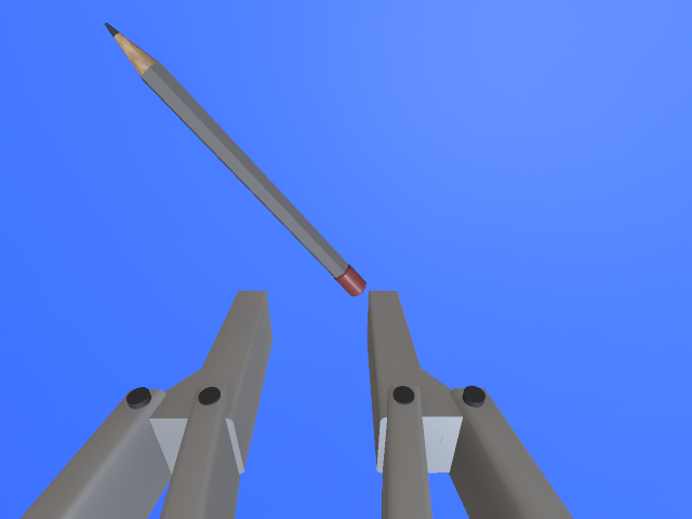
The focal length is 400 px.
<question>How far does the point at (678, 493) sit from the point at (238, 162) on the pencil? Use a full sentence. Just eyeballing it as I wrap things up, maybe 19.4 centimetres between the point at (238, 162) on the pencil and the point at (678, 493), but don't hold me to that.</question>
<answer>Measured point to point, the point at (238, 162) on the pencil and the point at (678, 493) are 36.4 centimetres apart.</answer>
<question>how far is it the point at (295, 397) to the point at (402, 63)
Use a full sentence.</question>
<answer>Going straight from the point at (295, 397) to the point at (402, 63) covers 18.4 centimetres.</answer>
